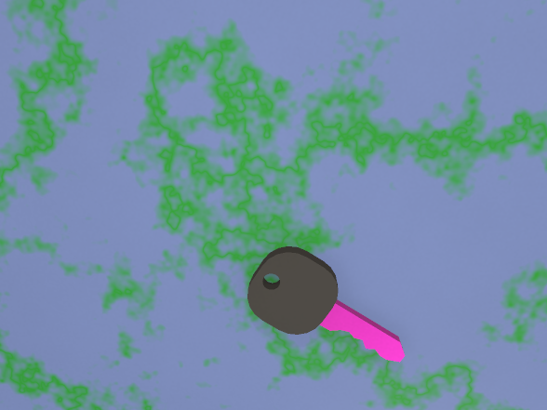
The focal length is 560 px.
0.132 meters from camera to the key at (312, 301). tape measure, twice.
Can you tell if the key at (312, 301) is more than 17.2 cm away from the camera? No.
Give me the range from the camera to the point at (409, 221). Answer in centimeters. 12.9 cm.
